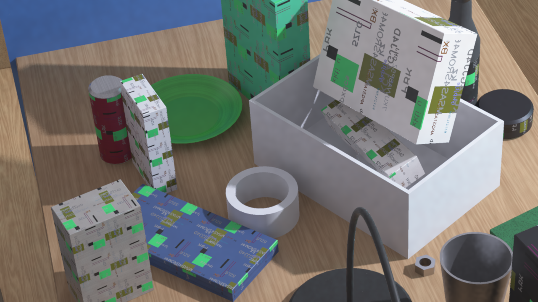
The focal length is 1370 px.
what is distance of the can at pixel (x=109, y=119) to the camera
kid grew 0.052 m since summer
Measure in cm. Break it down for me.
Real size: about 4.6 cm
Edge pixels: (94, 122), (125, 118)
Size in pixels = sqrt((125 - 94)^2 + (122 - 118)^2) = 31 px
Distance = focal length * real size / size in pixels = 1370 * 4.6 / 31 = 203.3 cm
